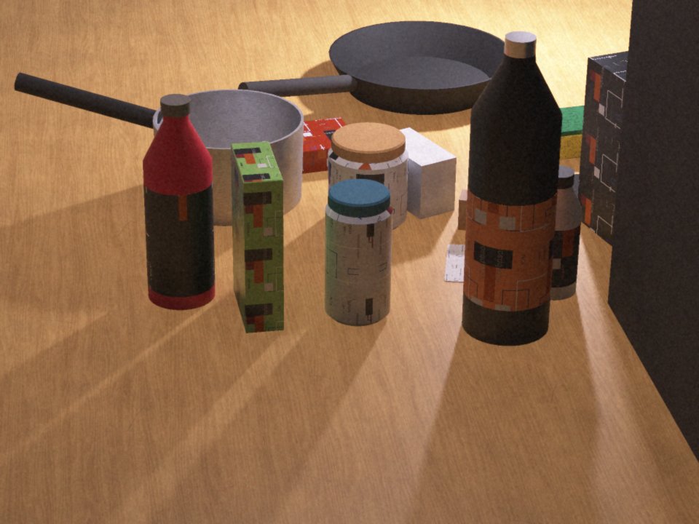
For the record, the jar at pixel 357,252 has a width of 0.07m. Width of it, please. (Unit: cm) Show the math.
Actual size ≈ 7.0 cm (given)
There's nothing to calculate: the width is 7.0 cm.
